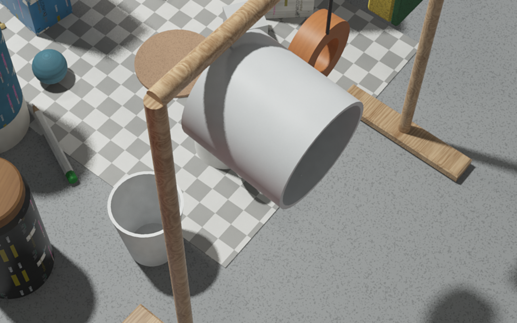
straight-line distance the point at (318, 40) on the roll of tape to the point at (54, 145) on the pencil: 43 cm
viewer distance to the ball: 104 cm
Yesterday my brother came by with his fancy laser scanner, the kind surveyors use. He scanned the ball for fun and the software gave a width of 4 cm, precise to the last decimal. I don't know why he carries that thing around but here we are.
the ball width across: 4 cm
